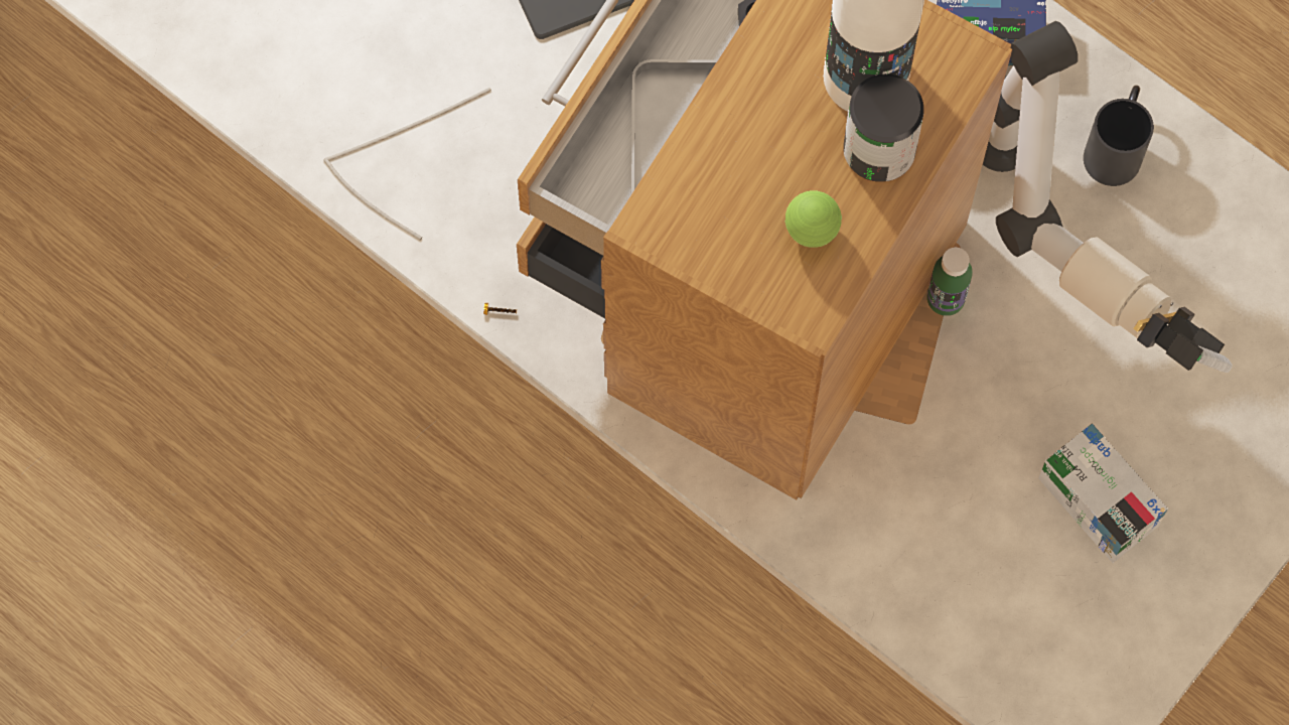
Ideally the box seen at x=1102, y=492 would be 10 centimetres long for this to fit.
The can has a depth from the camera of 324 centimetres.
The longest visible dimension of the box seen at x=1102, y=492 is 13 centimetres.
